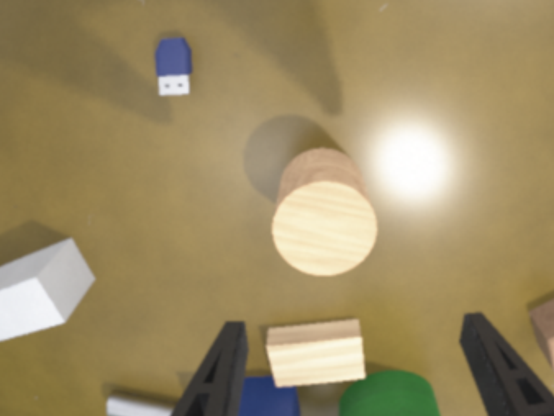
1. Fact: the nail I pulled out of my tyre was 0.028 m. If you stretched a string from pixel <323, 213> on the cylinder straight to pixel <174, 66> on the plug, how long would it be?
0.094 m
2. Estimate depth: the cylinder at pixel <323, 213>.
0.183 m
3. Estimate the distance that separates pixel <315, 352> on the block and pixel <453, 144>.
0.135 m
